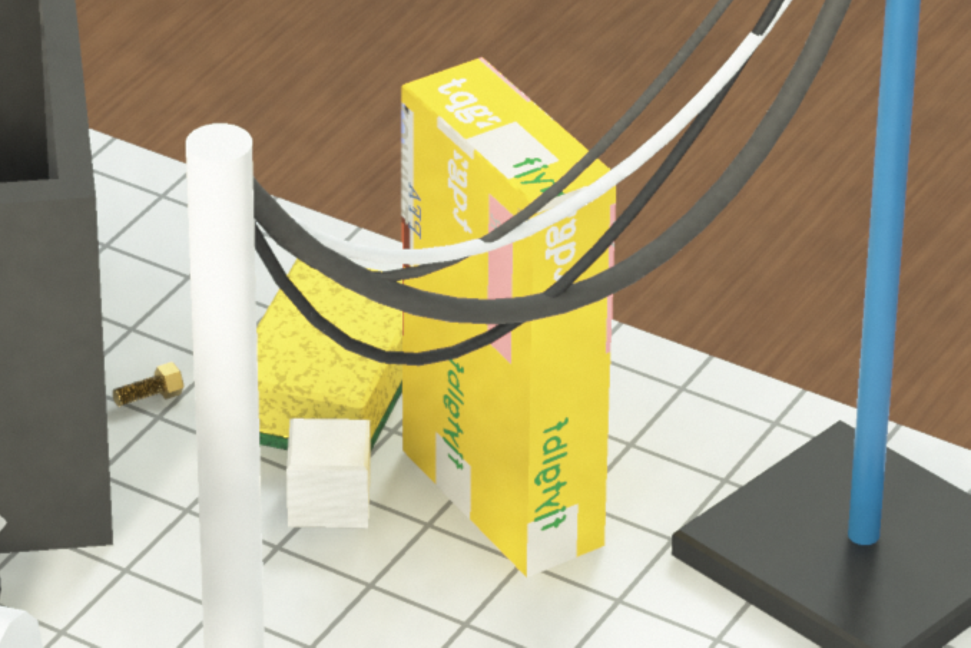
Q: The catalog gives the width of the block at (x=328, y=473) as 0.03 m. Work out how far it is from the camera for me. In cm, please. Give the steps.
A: True span = 3.0 cm (your figure)
Edge pixels: (286, 472), (370, 474)
Apparent span = √((370 − 286)² + (474 − 472)²) = 84 px
Focal length ≈ 4460 px
Depth = focal length × true span ÷ apparent span = 4460 × 3.0 ÷ 84 = 159.3 cm
